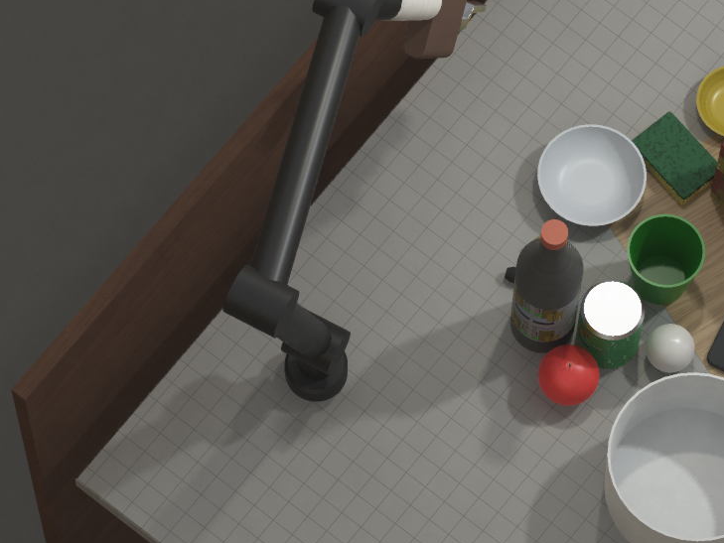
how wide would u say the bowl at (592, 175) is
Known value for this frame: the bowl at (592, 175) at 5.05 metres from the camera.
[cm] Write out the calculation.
Depth ~ 505.0 cm (as stated)
Endpoints: (555, 138), (629, 212)
Size in pixels = sqrt((629 - 555)**2 + (212 - 138)**2) = 105 px
Focal length ~ 4270 px
True size = depth * size in pixels / focal length = 505.0 * 105 / 4270 = 12.4 cm
